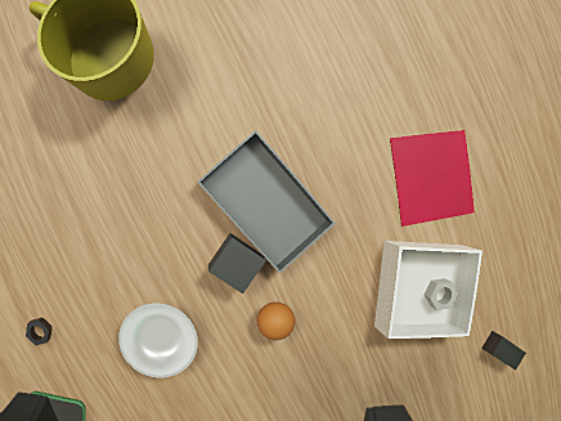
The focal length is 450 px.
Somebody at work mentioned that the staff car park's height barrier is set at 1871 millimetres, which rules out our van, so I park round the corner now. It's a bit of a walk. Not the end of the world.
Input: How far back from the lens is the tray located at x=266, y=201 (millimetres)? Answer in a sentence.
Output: The depth is 457 millimetres.
